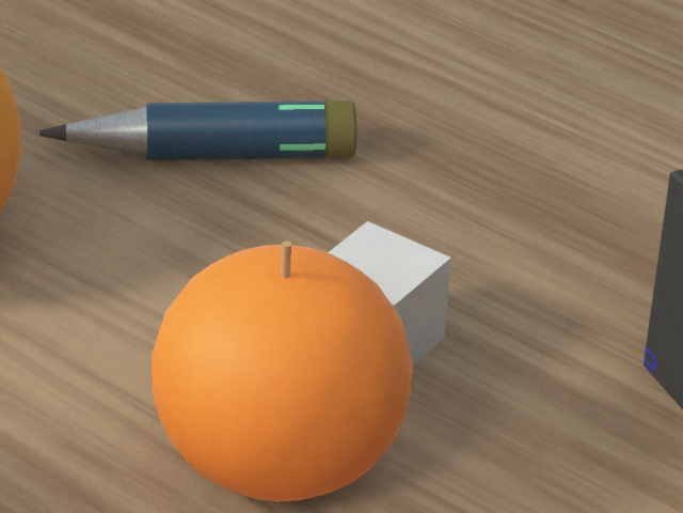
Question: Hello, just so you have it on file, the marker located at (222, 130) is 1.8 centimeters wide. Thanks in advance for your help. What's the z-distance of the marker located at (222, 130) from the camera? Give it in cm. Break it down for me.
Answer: Actual size ≈ 1.8 cm (from the question)
Endpoints: (197, 103), (198, 158)
Size in the image = sqrt((198 - 197)^2 + (158 - 103)^2) = 55 px
Focal length ≈ 2670 px
Depth = focal length * actual size / size in the image = 2670 * 1.8 / 55 = 87.4 cm
